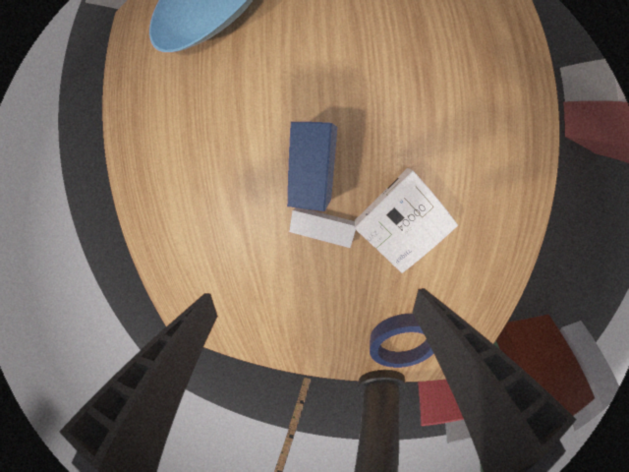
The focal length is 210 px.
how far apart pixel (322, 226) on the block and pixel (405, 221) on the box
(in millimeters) 79
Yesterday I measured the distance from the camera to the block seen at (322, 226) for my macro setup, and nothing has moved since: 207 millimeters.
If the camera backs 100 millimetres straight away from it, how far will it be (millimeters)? 307
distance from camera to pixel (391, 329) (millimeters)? 232
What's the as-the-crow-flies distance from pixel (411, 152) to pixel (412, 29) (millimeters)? 131
